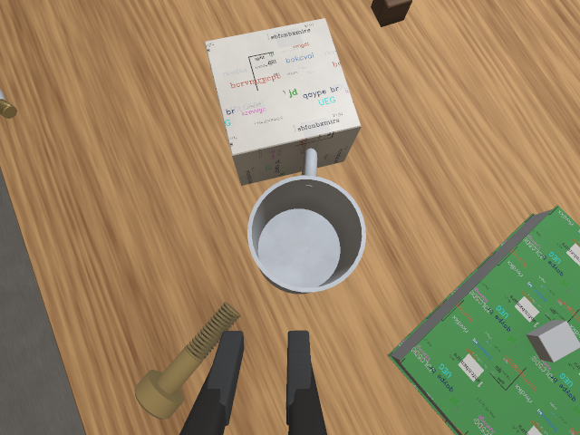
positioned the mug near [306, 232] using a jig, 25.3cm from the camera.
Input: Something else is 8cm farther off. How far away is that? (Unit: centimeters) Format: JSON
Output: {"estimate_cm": 33.3}
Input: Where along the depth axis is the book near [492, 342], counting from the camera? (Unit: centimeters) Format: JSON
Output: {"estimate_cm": 22}
